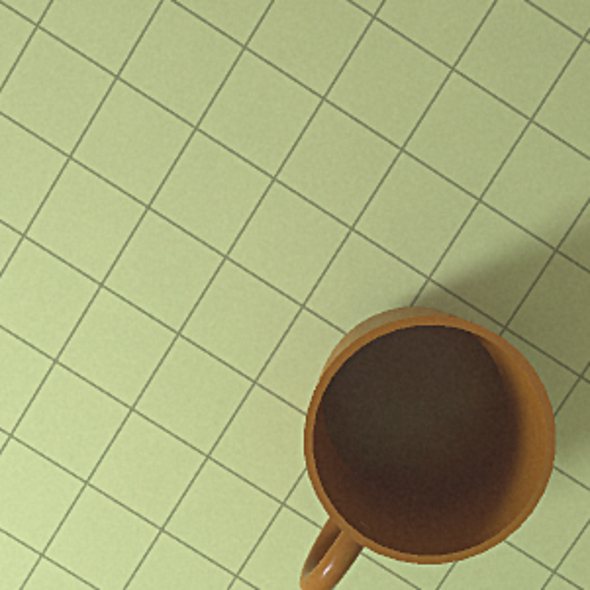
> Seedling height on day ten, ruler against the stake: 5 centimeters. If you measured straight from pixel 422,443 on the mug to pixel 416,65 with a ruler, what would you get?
15.7 centimeters
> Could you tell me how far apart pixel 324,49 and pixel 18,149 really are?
13.4 centimeters
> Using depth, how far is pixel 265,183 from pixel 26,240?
10.4 centimeters
